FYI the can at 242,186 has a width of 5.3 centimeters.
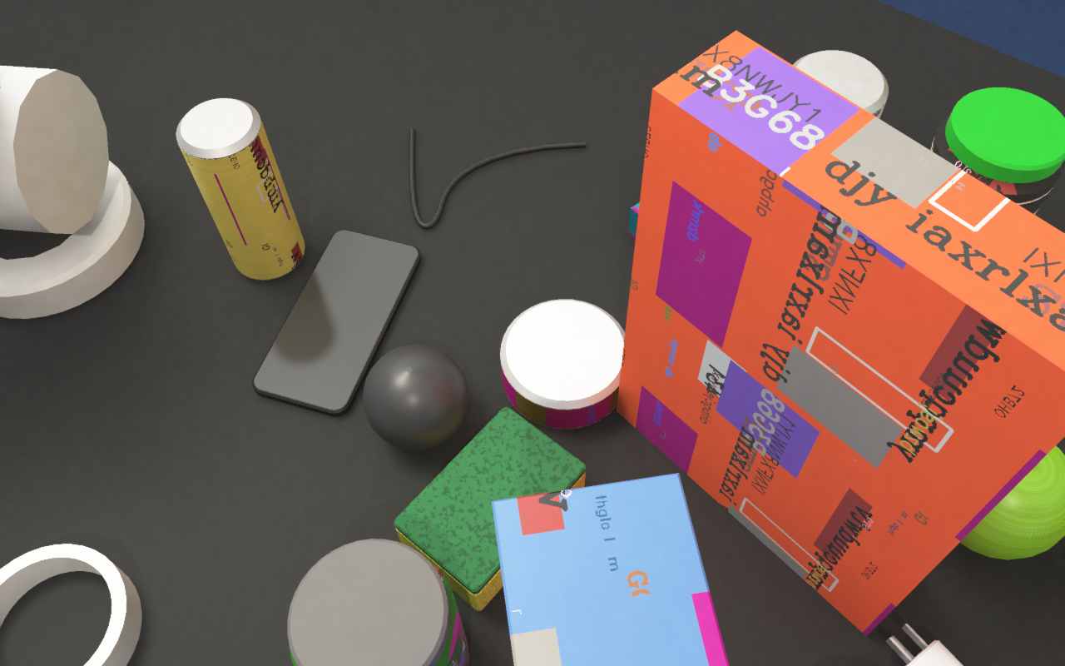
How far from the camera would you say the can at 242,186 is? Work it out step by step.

Physical size = 5.3 cm (given)
Opposite edges: (207, 205), (279, 172)
Size in the image = sqrt((279 - 207)**2 + (205 - 172)**2) = 79 px
Focal length ~ 940 px
Depth = focal length * physical size / size in the image = 940 * 5.3 / 79 = 63.1 cm
